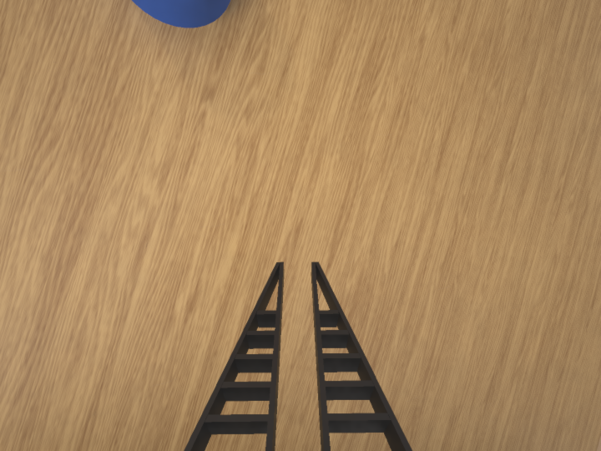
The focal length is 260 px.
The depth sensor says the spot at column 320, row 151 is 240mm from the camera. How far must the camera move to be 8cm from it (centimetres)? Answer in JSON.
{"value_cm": 16}
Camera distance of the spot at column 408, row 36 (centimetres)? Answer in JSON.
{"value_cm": 26.2}
